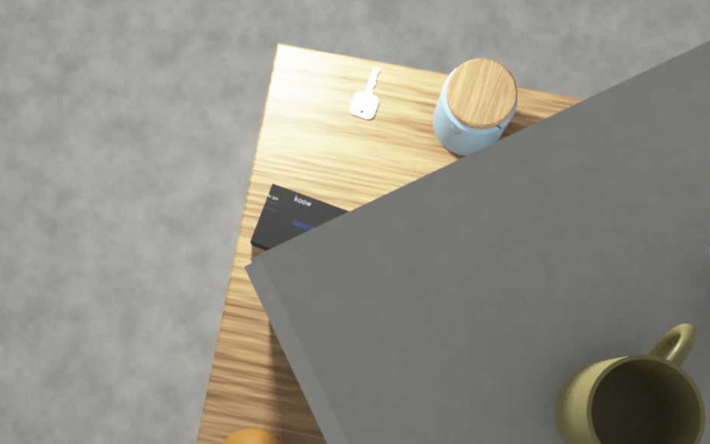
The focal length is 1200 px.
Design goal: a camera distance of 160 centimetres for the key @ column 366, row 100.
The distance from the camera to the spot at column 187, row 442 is 208.9 centimetres.
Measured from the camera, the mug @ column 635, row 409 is 87 centimetres away.
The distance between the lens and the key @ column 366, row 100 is 132.9 centimetres.
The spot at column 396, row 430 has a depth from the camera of 86.7 centimetres.
